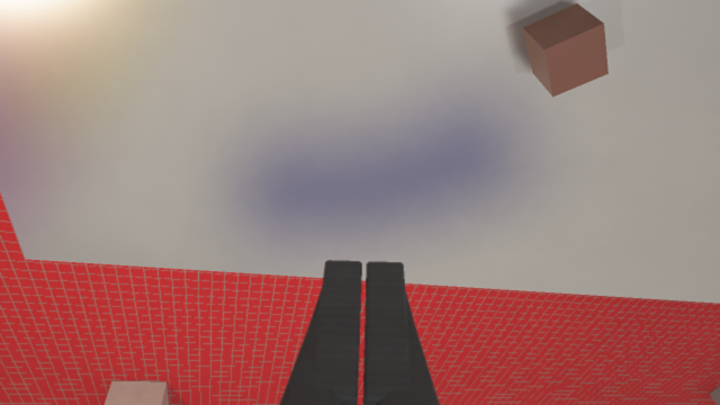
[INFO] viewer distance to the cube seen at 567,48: 0.244 m.
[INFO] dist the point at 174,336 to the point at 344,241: 1.355 m.
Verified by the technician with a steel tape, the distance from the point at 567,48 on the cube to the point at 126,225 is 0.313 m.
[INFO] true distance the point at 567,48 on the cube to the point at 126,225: 0.313 m.
